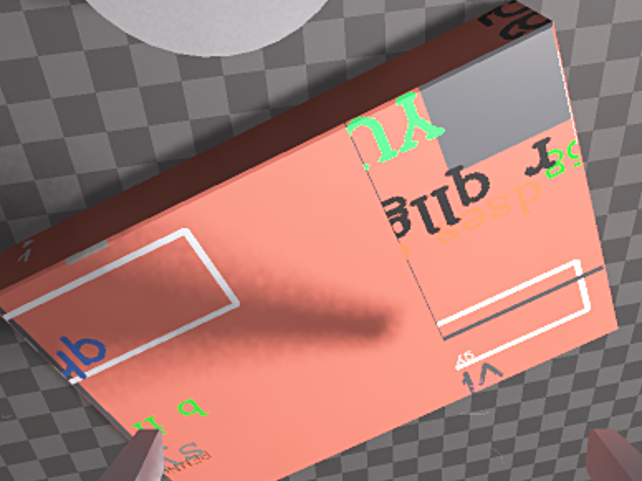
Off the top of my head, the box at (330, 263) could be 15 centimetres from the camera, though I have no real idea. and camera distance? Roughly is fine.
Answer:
~18 centimetres
